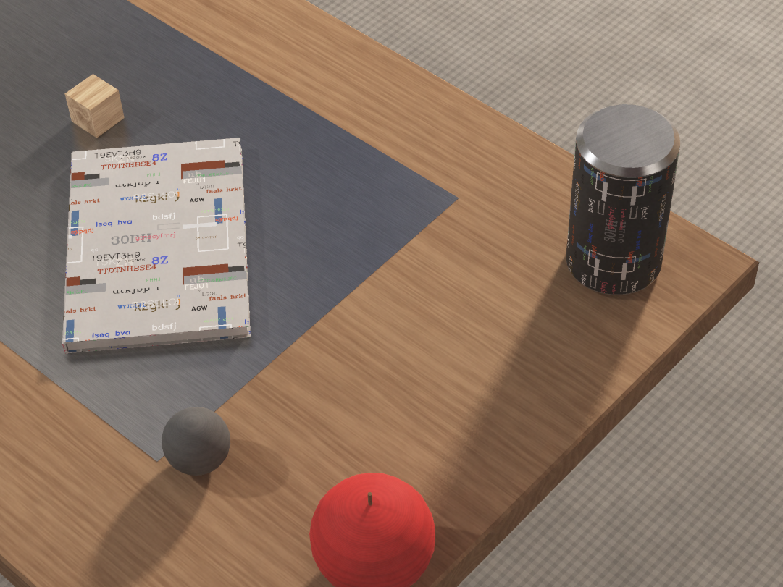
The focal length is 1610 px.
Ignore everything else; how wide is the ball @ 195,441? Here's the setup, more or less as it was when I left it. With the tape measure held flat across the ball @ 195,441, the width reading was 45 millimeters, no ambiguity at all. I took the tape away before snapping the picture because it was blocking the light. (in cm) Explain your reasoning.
Real size ≈ 4.5 cm, as given
So the width is 4.5 cm.
